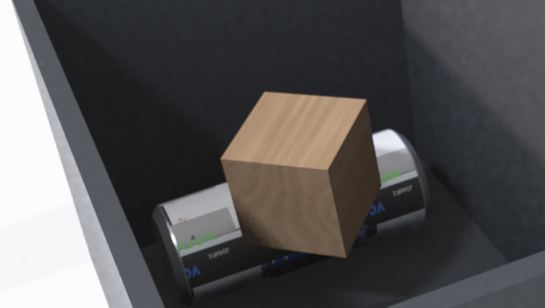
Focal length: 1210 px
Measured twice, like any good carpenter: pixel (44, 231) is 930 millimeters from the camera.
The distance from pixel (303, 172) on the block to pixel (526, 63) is 141 millimeters.
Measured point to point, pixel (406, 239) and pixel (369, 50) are 137 millimeters apart.
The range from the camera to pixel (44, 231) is 930 millimeters.
